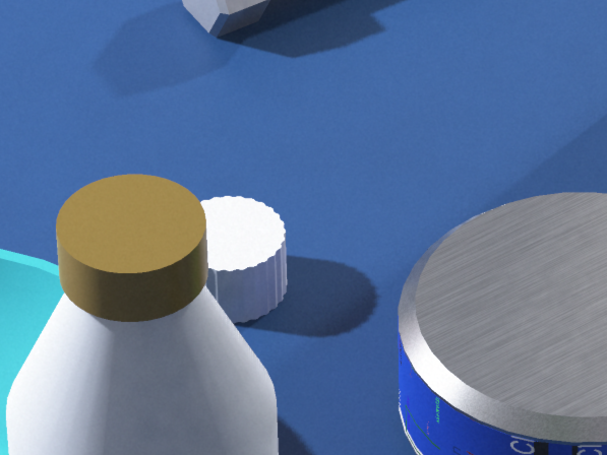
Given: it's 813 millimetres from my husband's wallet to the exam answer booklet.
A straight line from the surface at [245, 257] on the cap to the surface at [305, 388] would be 35 millimetres long.
